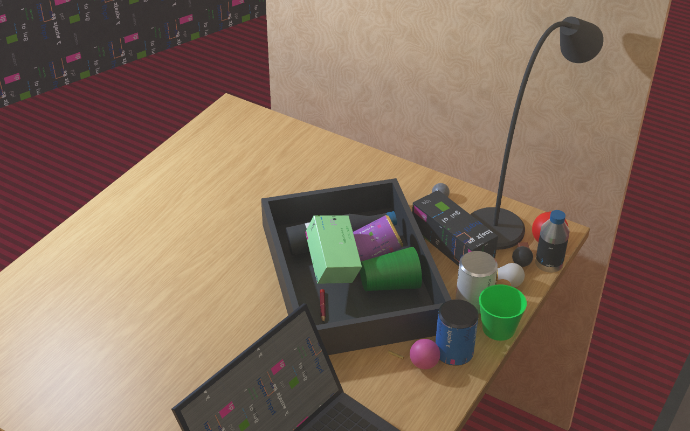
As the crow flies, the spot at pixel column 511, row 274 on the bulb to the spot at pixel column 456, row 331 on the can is 0.8 feet.
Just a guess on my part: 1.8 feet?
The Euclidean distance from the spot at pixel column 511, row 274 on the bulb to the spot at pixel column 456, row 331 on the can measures 0.8 feet.
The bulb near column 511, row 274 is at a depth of 6.8 feet.
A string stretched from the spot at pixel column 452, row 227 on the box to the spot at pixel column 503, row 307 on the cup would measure 0.7 feet.
